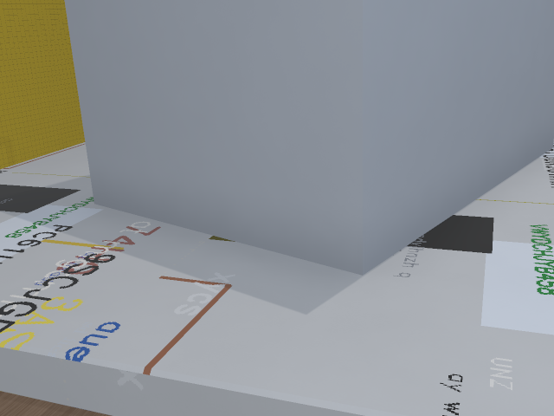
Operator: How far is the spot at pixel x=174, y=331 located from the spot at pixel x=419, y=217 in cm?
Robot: ~18.1 cm
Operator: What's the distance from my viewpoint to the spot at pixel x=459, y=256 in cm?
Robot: ~35.4 cm
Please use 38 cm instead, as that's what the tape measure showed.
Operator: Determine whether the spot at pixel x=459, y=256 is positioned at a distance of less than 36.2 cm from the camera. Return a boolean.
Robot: False
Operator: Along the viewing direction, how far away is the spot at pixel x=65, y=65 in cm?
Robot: ~300.6 cm
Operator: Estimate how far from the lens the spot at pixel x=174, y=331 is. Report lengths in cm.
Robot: ~30.3 cm
